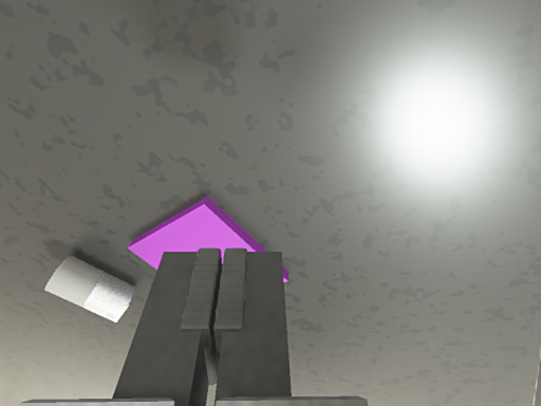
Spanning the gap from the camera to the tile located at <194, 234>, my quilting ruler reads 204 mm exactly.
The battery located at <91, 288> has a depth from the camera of 242 mm.
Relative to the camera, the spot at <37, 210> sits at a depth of 227 mm.
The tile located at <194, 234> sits 204 mm from the camera.
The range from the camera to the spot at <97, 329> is 337 mm.
